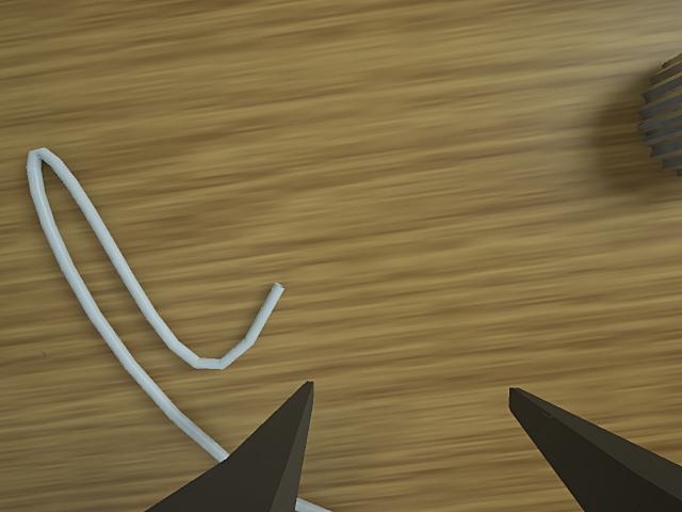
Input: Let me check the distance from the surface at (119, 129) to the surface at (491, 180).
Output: Around 0.14 m.
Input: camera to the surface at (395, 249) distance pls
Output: Around 0.123 m.
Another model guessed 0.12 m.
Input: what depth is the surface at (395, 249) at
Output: Around 0.123 m.
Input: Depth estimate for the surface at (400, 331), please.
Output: Around 0.125 m.
